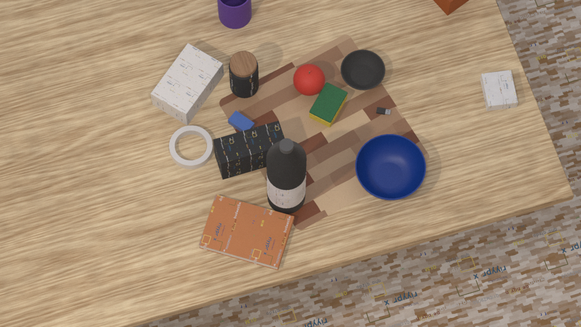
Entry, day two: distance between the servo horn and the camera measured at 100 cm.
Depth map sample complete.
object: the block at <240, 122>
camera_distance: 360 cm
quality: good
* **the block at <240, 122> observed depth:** 360 cm.
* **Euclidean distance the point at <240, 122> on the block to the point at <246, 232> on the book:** 28 cm.
